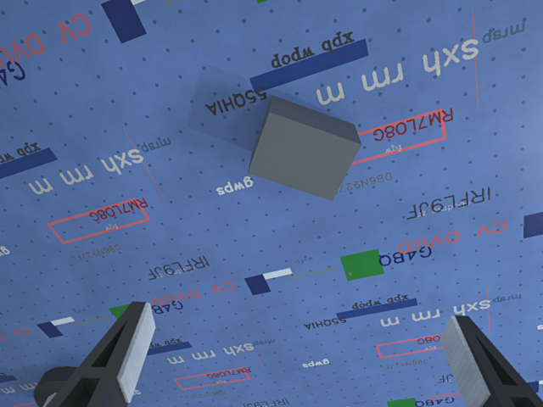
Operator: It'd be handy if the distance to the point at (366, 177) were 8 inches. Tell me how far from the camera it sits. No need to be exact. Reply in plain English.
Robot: Its depth is about 11 inches.
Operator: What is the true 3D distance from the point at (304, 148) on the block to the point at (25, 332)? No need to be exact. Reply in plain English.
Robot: They're about 14 inches apart.
